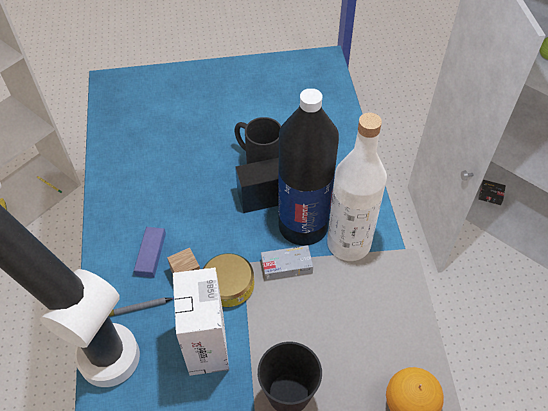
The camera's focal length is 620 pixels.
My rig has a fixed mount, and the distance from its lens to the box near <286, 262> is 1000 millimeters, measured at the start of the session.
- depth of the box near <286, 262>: 1000 millimeters
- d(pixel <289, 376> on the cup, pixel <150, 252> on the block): 308 millimeters
